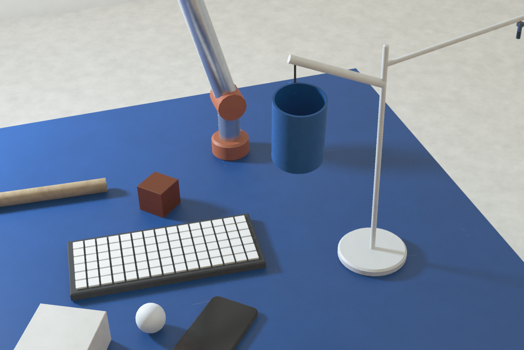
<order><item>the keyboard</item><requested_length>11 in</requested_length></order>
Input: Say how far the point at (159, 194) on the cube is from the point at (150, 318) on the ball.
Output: 10.9 in
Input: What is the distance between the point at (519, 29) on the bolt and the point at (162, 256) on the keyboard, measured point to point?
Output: 24.7 in
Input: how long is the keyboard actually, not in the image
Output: 11.8 in
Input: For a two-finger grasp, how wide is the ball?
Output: 1.6 in
